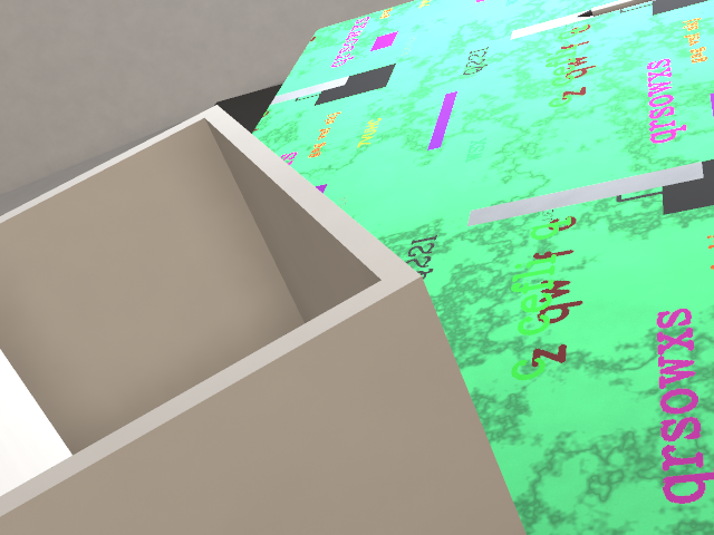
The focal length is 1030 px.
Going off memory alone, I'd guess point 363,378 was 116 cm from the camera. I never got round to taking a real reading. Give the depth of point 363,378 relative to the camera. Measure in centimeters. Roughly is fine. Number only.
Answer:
39
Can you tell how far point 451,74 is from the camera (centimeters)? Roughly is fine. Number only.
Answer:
101
